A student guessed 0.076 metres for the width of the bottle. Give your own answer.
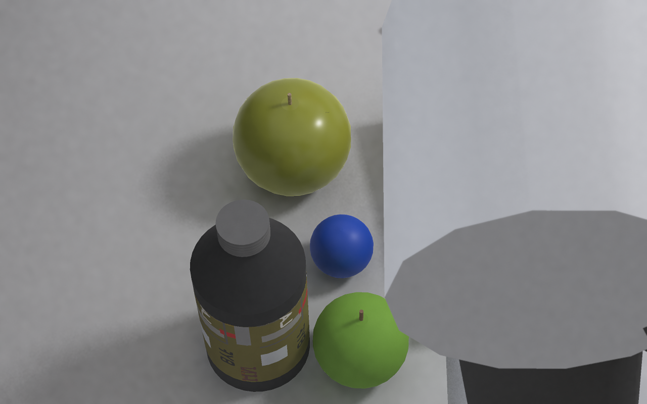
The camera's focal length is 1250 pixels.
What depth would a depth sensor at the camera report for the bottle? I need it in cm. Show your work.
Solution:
Real span ≈ 6.6 cm
Edges: (196, 299), (307, 292)
Span in the image = √((307 - 196)² + (299 - 292)²) = 111 px
Distance = focal length × real span / span in the image = 1250 × 6.6 / 111 = 74.3 cm
